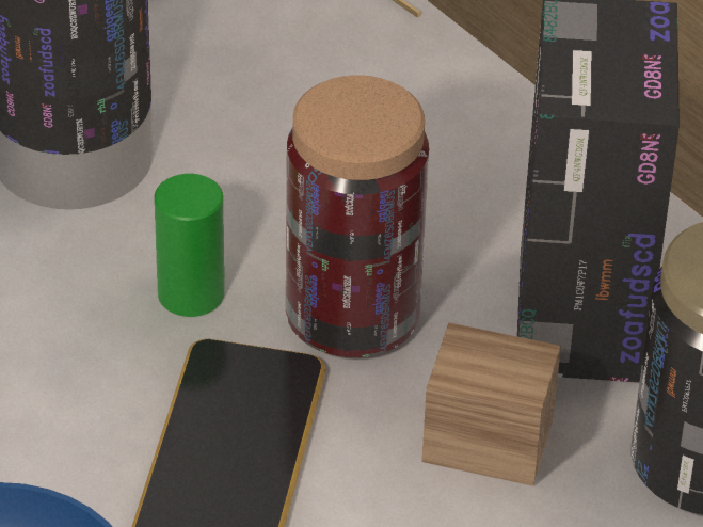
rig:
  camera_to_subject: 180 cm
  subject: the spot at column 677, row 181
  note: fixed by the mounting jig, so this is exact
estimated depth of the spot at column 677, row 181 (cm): 180
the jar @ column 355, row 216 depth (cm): 120
